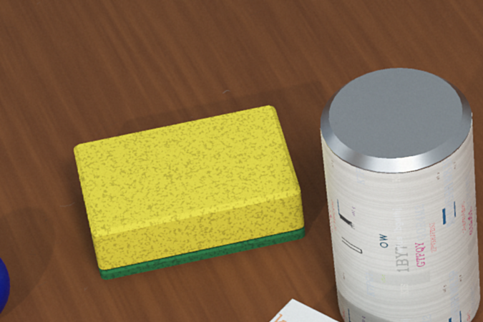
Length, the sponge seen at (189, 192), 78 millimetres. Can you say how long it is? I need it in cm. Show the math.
Physical size ≈ 7.8 cm, as given
There's nothing to calculate: the length is 7.8 cm.
